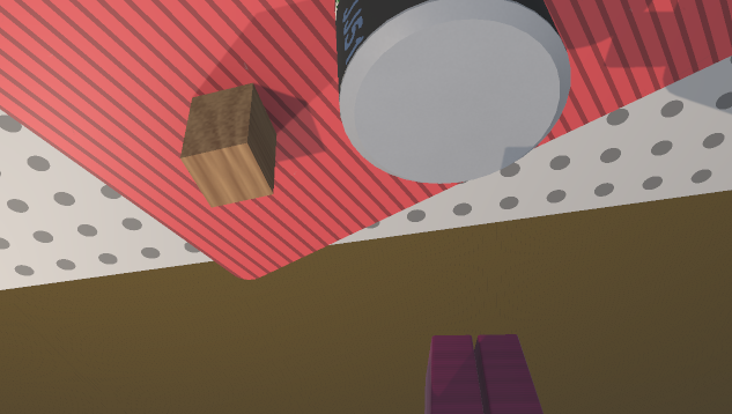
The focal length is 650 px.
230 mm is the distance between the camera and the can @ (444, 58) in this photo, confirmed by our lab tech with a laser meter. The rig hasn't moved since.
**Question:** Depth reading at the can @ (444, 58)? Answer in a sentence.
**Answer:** The can @ (444, 58) is at a depth of 230 mm.

